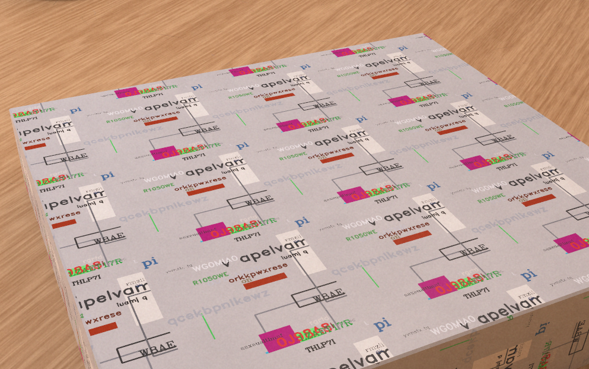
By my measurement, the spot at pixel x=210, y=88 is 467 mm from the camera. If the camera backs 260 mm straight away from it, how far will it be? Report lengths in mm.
It works out to 727 mm.
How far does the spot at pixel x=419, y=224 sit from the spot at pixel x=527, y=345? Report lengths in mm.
Straight line: 72 mm.
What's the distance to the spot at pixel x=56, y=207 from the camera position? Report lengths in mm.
It's 364 mm away.
